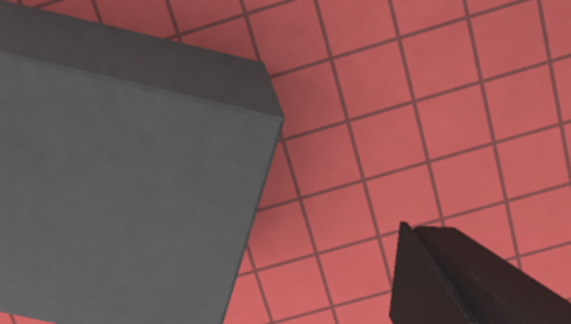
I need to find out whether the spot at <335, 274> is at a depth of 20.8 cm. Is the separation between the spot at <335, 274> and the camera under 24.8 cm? yes
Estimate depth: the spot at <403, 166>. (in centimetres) 20.3 cm or so.
